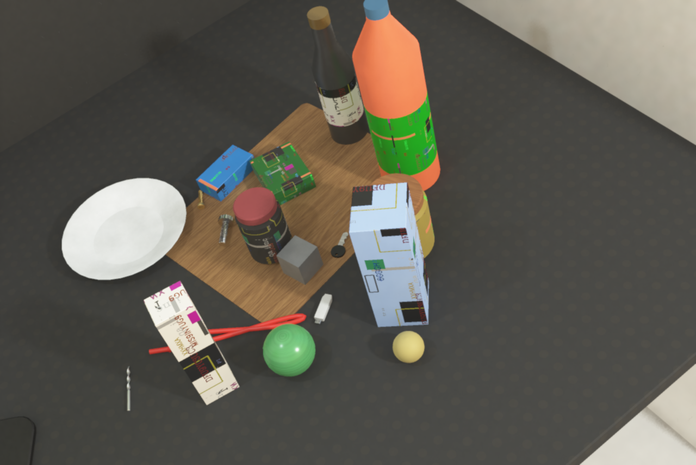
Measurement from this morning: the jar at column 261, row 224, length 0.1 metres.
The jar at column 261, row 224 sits 1.1 metres from the camera.
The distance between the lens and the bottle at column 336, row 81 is 1.2 metres.
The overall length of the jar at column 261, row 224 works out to 0.1 metres.
